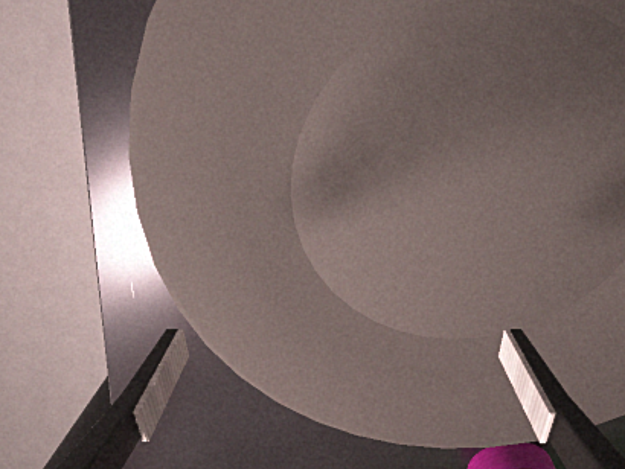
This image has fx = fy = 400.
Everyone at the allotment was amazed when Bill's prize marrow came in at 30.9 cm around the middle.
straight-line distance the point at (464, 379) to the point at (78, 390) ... 132.9 cm
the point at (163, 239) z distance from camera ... 15.4 cm
